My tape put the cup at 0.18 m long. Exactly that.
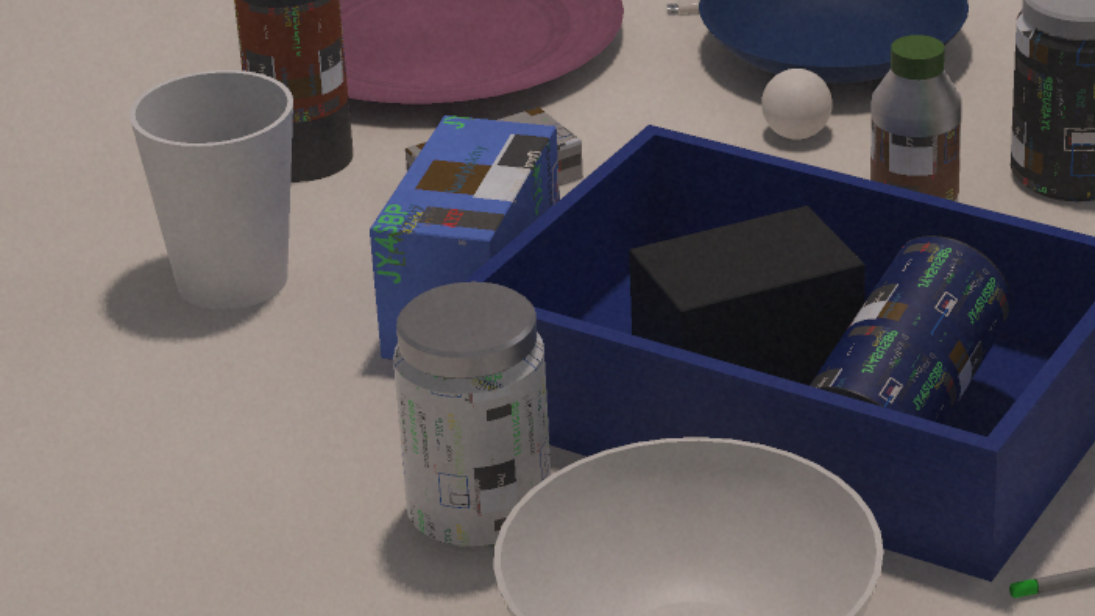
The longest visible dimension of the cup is 0.18 m.
